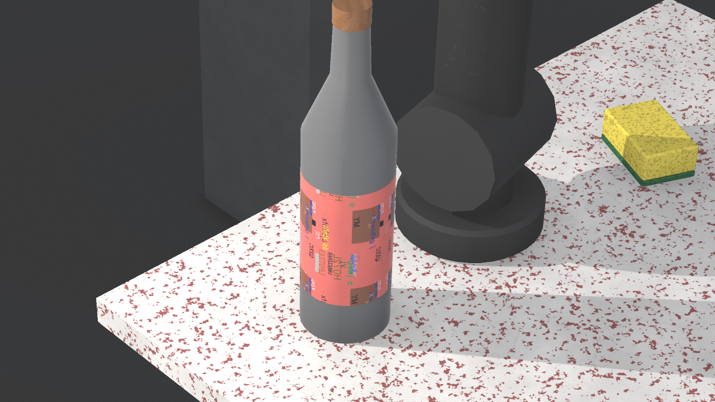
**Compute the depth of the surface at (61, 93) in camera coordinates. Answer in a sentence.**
It's about 3.53 m away.

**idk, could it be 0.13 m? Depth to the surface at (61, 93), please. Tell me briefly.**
Depth: 3.53 m.

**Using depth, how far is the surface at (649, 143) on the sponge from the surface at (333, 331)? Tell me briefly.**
Looks like 0.38 m.

